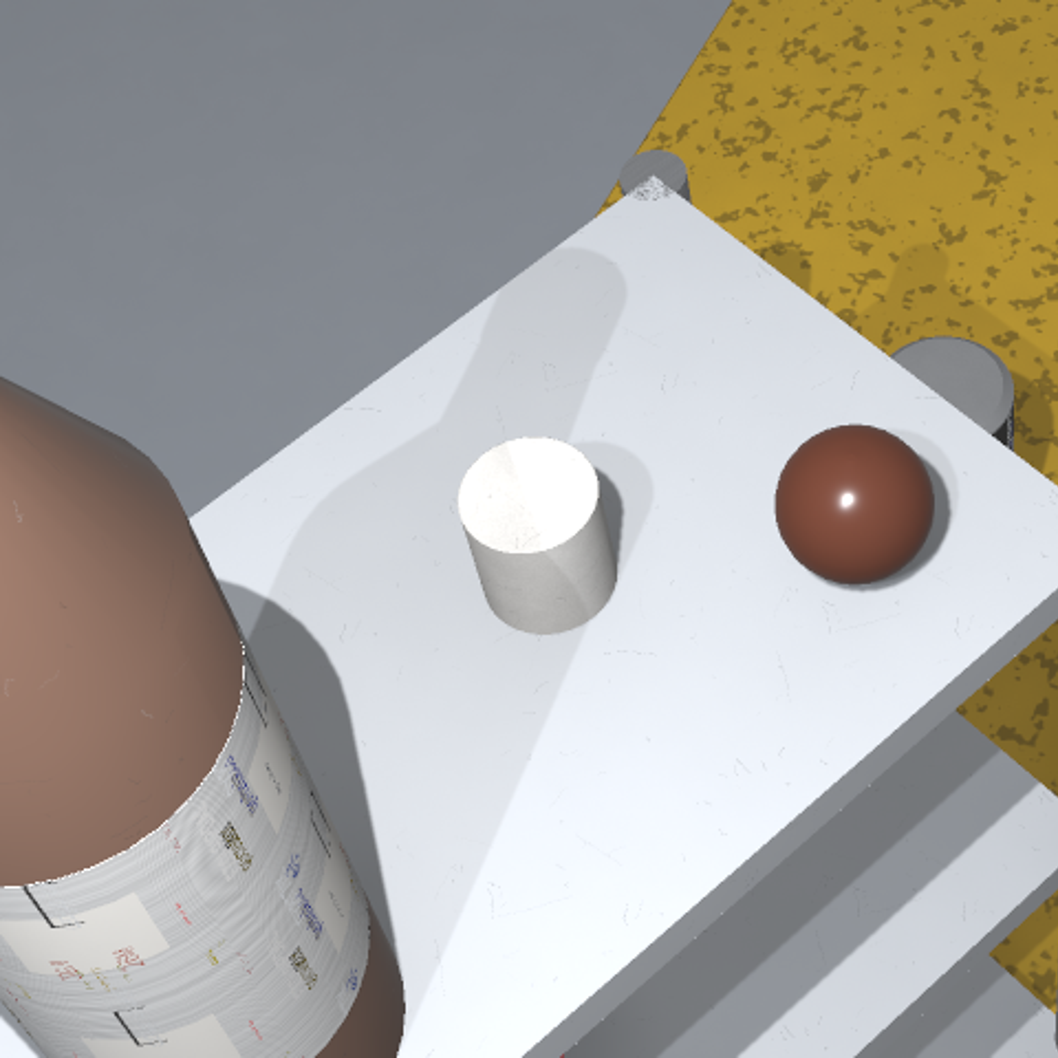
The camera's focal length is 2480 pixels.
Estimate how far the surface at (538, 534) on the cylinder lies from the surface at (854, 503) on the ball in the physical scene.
Approx. 76 mm
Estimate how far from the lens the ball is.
Approx. 597 mm
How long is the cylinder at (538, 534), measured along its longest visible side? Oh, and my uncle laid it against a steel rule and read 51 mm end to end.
51 mm
